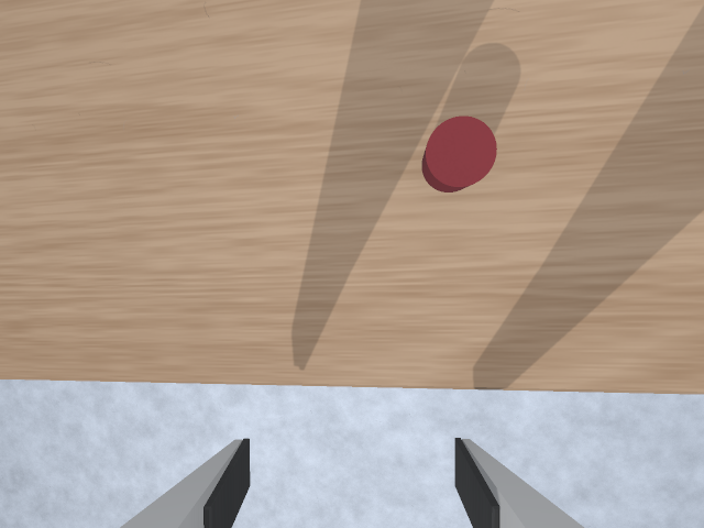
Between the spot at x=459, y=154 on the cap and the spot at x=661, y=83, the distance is 75 mm.
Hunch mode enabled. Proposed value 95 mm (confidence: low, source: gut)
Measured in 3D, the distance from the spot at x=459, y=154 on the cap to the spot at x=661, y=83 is 75 mm.
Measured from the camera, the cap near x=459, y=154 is 102 mm away.
